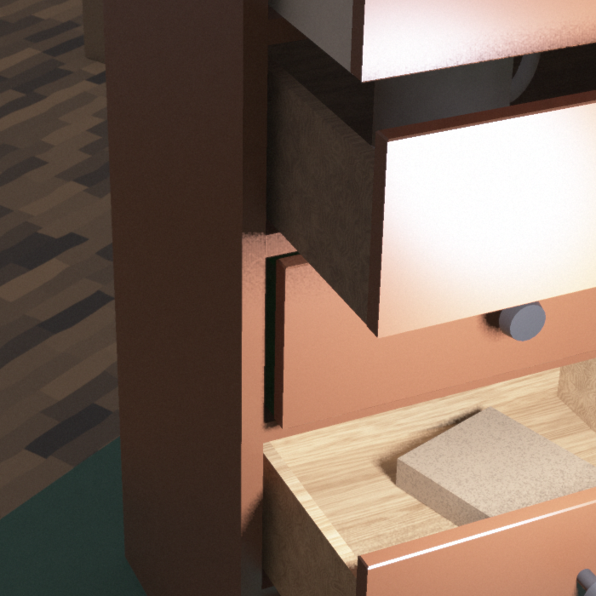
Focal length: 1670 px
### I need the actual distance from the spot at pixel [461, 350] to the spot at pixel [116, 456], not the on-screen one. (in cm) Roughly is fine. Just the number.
47

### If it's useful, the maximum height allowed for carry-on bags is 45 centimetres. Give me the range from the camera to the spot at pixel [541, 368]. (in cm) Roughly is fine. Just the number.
104

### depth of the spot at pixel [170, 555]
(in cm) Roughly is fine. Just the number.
114

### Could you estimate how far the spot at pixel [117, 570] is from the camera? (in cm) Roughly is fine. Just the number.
125

